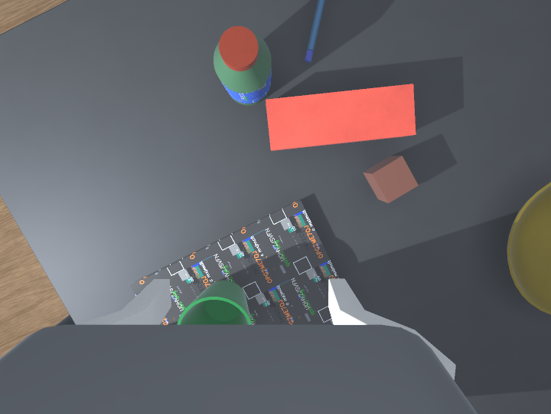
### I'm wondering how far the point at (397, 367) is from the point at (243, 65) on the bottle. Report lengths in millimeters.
254 mm

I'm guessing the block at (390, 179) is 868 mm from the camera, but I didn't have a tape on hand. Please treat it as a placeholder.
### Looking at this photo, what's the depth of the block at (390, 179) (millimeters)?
378 mm

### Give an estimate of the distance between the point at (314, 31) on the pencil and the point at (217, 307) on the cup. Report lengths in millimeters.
330 mm

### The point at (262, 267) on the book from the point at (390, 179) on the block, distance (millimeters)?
175 mm

